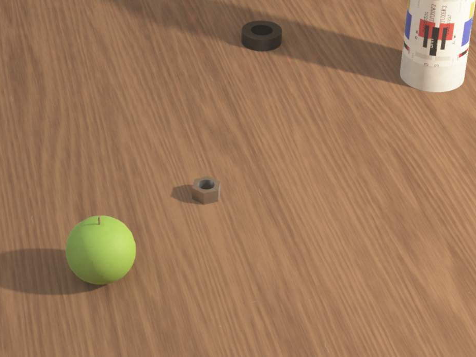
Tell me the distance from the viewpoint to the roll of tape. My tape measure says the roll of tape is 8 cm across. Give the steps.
True size ~ 8.0 cm (your figure)
Endpoints: (241, 36), (281, 36)
Size in pixels = 281 - 241 = 40 px
Focal length ~ 1260 px
Depth = focal length * true size / size in pixels = 1260 * 8.0 / 40 = 252.0 cm
